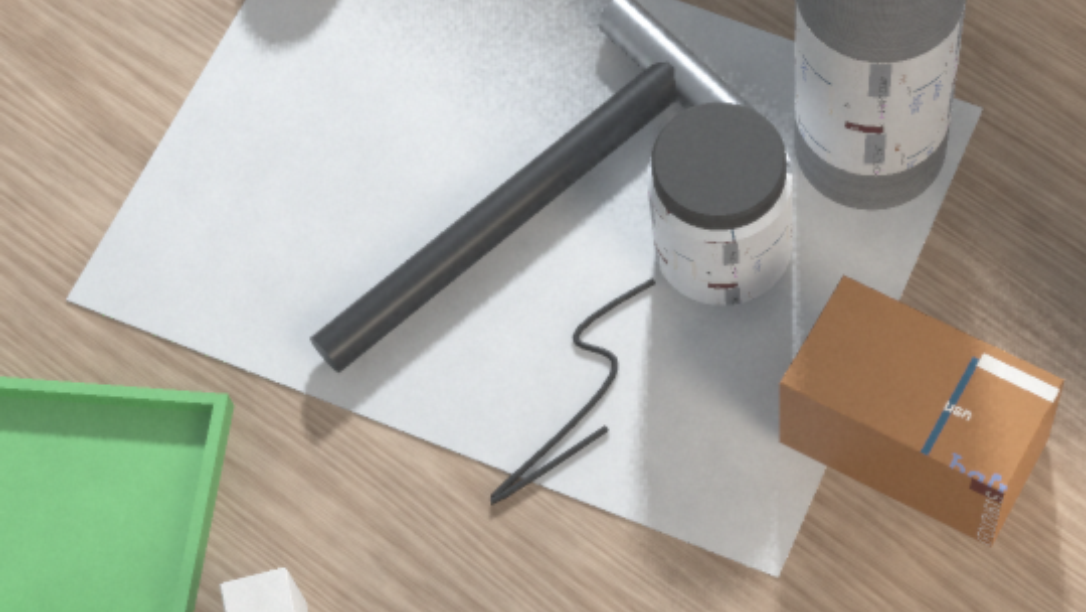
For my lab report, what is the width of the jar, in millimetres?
About 74 mm

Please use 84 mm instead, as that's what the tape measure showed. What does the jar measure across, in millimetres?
84 mm

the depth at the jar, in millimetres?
About 1325 mm

